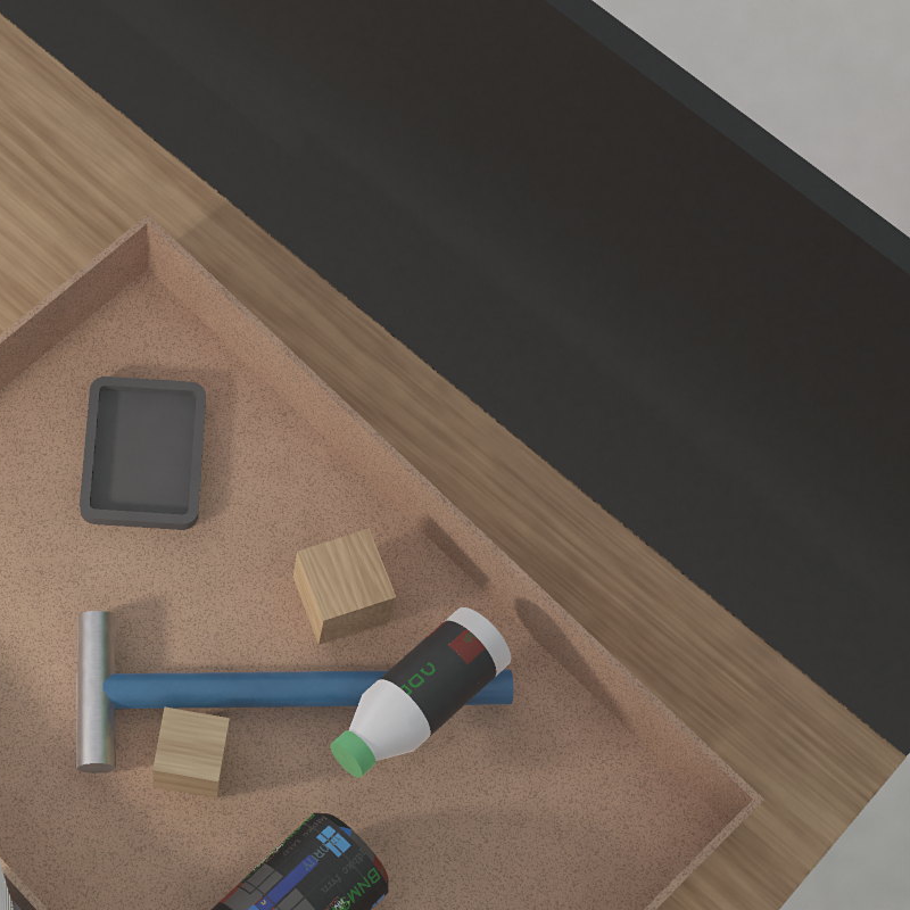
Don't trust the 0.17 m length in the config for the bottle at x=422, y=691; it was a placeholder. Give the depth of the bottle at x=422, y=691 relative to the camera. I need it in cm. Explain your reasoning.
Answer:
Actual size ≈ 14.1 cm
Opposite edges: (341, 765), (493, 626)
Size in pixels = √((493 - 341)² + (765 - 626)²) = 206 px
Focal length ≈ 2270 px
Depth = focal length · actual size / size in pixels = 2270 · 14.1 / 206 = 155.4 cm
